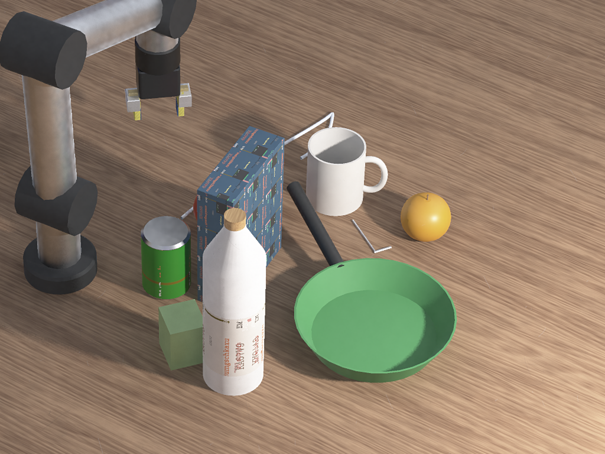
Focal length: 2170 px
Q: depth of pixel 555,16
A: 3.81 metres or so.
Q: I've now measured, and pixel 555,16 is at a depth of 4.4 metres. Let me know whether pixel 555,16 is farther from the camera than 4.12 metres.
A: Yes
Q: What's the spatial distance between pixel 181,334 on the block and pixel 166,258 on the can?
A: It comes to 0.16 metres.
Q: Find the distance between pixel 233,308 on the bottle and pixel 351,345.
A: It comes to 0.31 metres.
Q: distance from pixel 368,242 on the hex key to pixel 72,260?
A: It comes to 0.53 metres.
